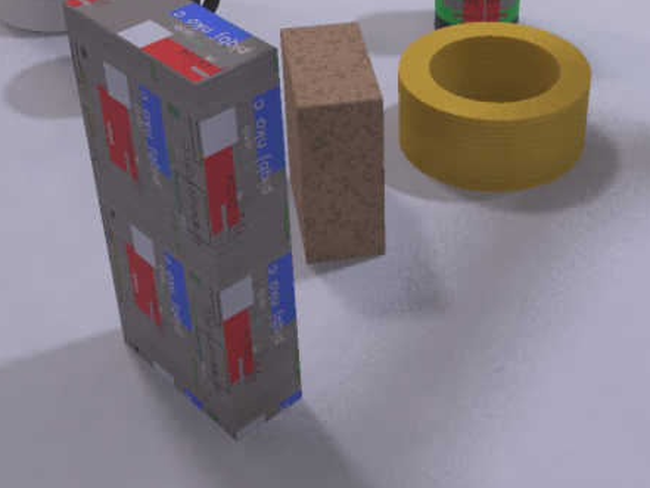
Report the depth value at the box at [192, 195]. 0.452 m
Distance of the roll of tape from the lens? 0.647 m
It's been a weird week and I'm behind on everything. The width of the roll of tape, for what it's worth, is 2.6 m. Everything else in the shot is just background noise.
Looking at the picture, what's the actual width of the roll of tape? That 2.6 m doesn't fit this picture. I'd estimate 0.107 m.
